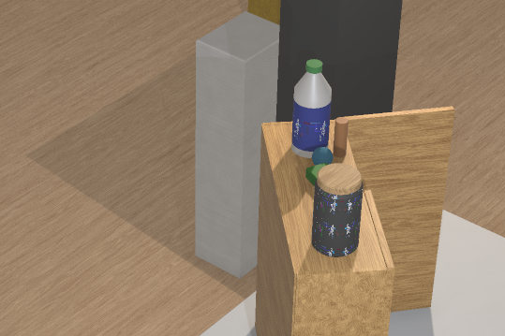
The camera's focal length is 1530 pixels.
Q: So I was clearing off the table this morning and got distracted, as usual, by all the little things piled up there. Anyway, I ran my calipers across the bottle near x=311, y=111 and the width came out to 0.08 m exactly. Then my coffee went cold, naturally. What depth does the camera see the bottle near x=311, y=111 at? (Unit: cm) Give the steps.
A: Real size ≈ 8.0 cm (from the question)
Edges: (293, 107), (330, 109)
Size in the image = sqrt((330 - 293)^2 + (109 - 107)^2) = 37 px
Depth = focal length * real size / size in the image = 1530 * 8.0 / 37 = 330.8 cm
